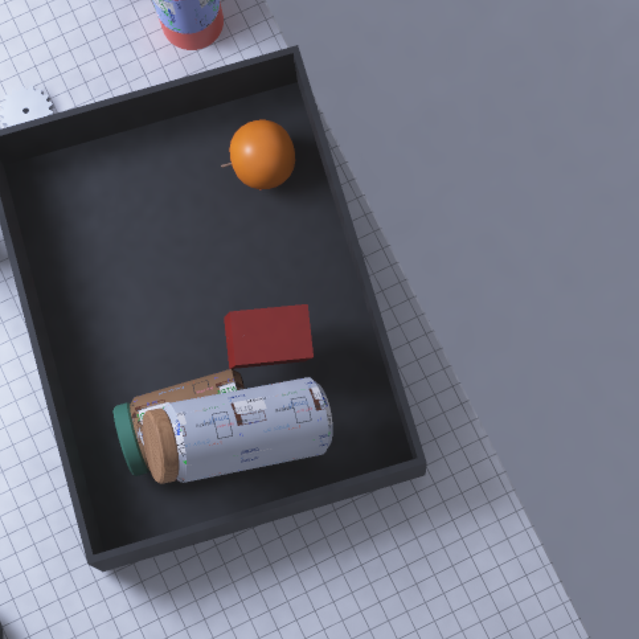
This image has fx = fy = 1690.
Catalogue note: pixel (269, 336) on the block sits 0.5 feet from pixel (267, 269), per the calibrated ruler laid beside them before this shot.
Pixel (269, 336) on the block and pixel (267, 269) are 0.5 feet apart.
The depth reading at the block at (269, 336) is 5.5 feet.
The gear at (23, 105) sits 6.1 feet from the camera.
